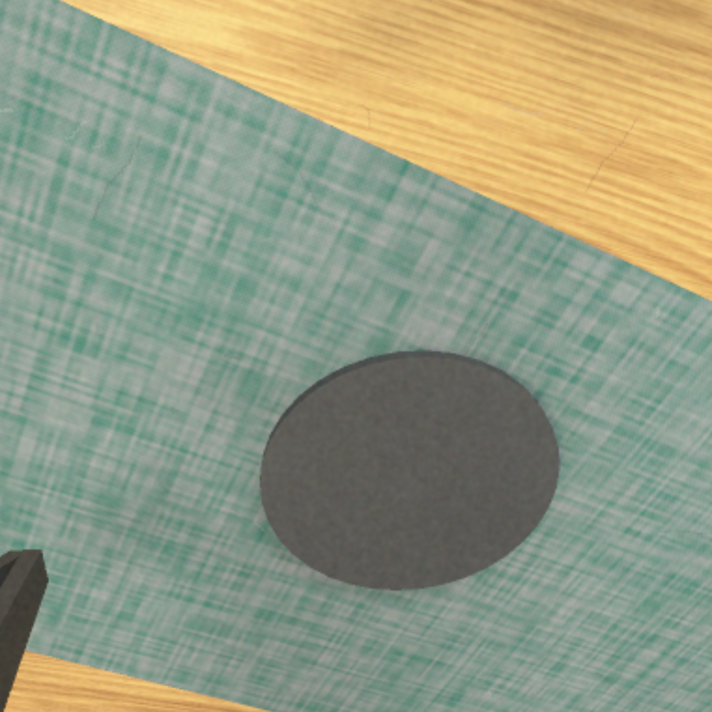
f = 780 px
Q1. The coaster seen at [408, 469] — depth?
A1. 25.3 centimetres

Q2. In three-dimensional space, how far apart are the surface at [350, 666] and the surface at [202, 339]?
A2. 15.7 centimetres

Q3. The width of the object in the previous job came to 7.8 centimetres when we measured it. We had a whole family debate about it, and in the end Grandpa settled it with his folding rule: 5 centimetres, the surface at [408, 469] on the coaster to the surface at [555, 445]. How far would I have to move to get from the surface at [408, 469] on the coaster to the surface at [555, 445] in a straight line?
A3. 5 centimetres

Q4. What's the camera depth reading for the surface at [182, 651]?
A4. 31.1 centimetres

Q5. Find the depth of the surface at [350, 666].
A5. 32.3 centimetres

